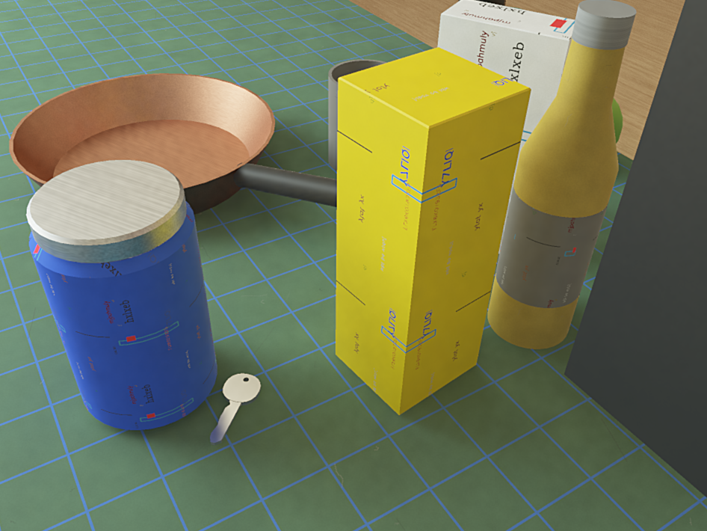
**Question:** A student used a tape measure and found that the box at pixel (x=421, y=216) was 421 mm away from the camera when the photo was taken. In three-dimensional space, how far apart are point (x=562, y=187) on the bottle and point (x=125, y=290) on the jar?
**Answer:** I get 316 mm.

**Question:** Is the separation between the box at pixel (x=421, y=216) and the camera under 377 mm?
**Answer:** no

